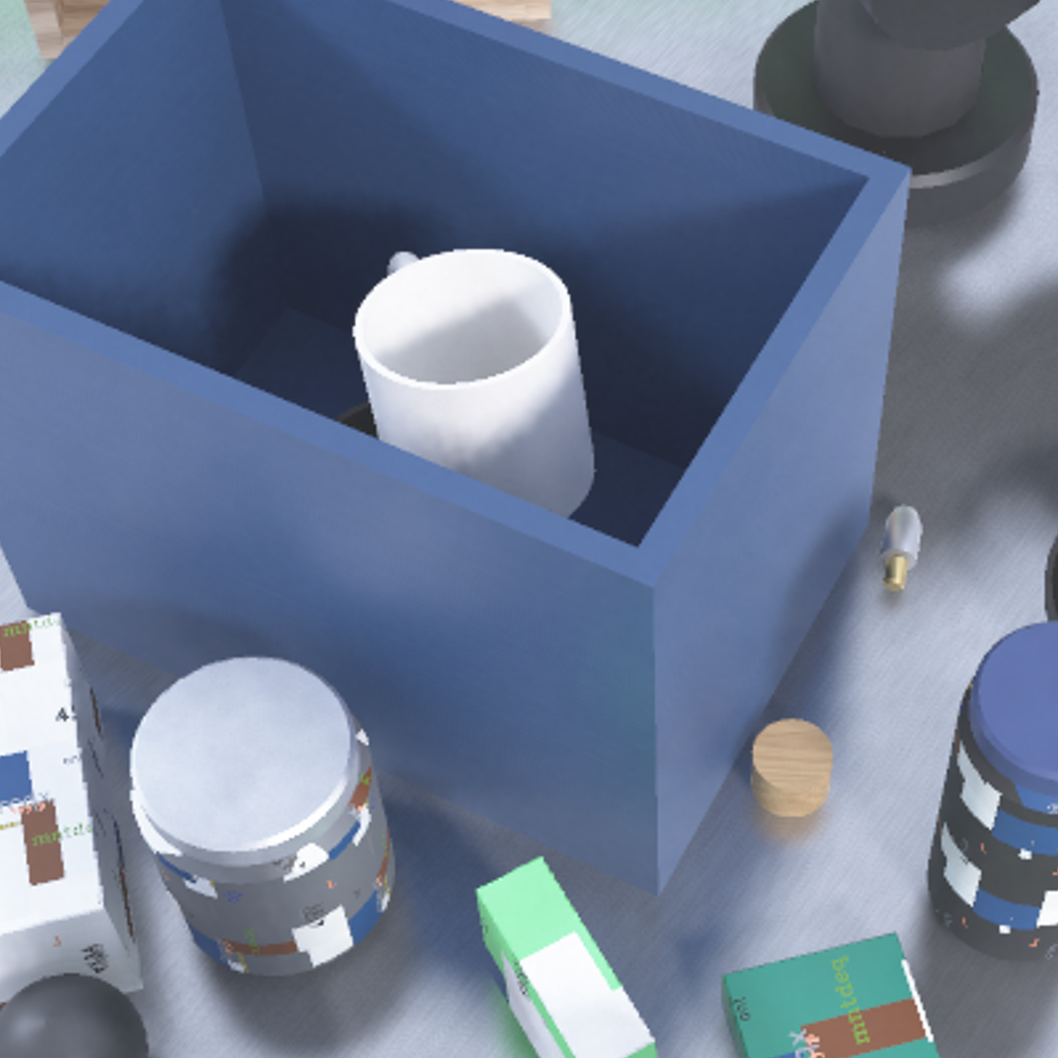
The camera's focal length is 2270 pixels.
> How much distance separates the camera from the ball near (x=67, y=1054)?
The ball near (x=67, y=1054) has a depth from the camera of 796 millimetres.
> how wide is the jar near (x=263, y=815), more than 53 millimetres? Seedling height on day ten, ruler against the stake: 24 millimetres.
yep
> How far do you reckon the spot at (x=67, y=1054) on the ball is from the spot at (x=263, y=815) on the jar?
Between the spot at (x=67, y=1054) on the ball and the spot at (x=263, y=815) on the jar, the distance is 110 millimetres.
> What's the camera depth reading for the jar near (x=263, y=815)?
Seen from the camera, the jar near (x=263, y=815) lies at a depth of 790 millimetres.
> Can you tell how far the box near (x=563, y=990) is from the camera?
The distance from the camera to the box near (x=563, y=990) is 790 millimetres.
